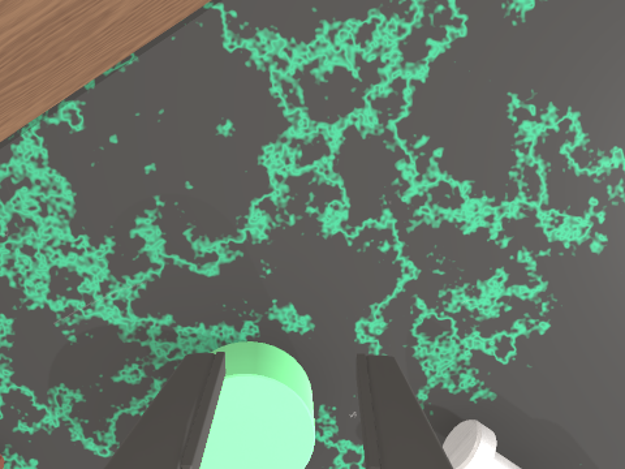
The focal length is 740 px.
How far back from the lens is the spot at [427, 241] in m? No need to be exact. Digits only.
0.26
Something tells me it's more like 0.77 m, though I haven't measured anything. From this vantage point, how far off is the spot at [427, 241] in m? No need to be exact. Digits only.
0.26
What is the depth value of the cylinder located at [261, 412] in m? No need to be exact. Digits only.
0.25
